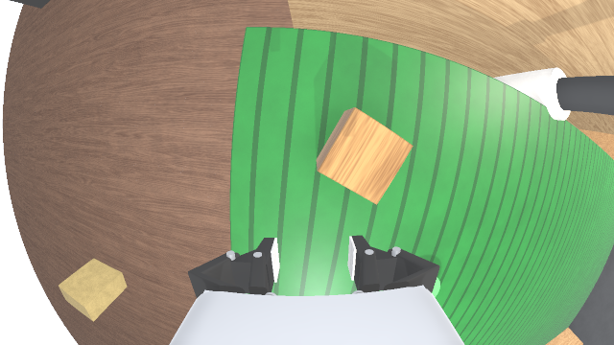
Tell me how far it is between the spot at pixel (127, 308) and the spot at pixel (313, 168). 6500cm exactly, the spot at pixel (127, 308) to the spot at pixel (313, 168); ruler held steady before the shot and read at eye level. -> That 6500cm doesn't fit this picture. I'd estimate 213.9cm.
